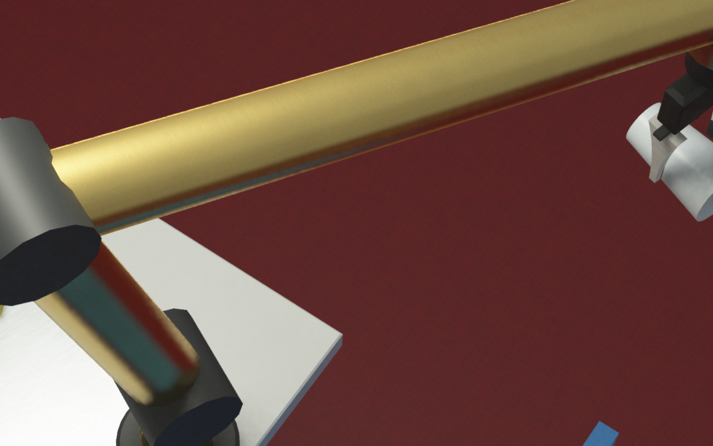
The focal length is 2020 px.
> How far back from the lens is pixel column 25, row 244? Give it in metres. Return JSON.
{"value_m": 1.3}
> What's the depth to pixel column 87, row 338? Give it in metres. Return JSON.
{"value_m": 1.5}
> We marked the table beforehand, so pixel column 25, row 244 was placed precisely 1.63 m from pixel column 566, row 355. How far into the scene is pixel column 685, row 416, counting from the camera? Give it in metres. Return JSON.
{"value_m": 2.8}
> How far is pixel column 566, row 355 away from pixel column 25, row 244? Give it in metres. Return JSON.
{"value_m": 1.63}
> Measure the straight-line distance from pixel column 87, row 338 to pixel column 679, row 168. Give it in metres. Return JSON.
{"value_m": 0.65}
